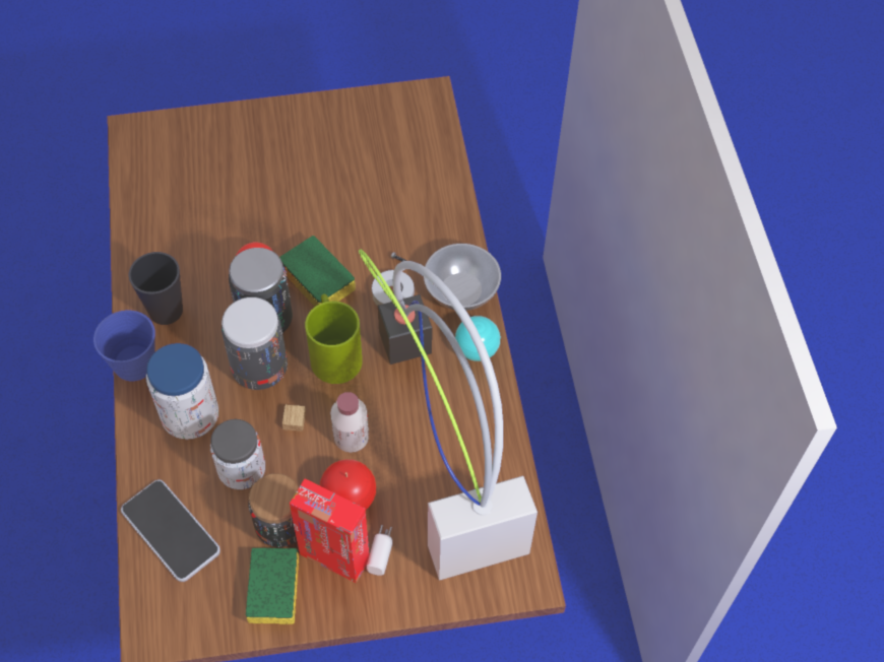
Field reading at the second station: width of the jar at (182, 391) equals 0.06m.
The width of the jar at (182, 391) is 0.06m.
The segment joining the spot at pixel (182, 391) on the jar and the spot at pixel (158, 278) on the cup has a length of 0.2m.
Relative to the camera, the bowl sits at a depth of 1.48m.
